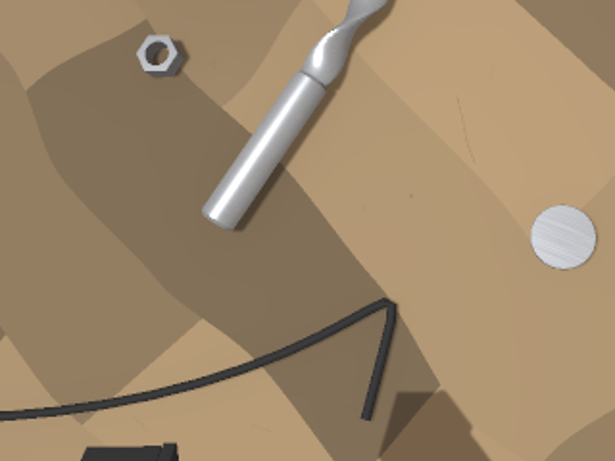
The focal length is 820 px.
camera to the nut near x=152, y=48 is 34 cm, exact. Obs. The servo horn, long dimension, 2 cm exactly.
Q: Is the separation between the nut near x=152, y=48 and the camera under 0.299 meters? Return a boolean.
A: False
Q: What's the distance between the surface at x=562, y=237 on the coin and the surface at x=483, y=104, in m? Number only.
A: 0.06
